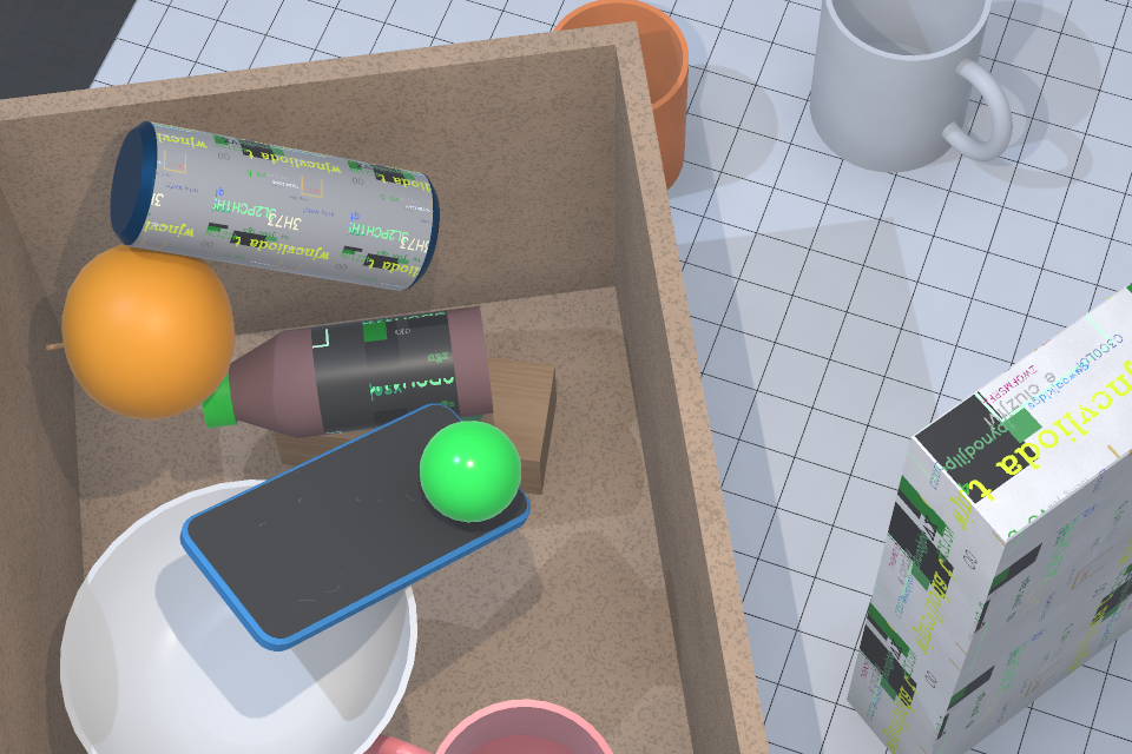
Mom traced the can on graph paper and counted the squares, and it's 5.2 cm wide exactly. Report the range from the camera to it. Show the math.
Physical size ≈ 5.2 cm (from the question)
Opposite edges: (264, 267), (286, 148)
Apparent size = √((286 - 264)² + (267 - 148)²) = 121 px
Focal length ≈ 2500 px
Depth = focal length · physical size / apparent size = 2500 · 5.2 / 121 = 107.4 cm
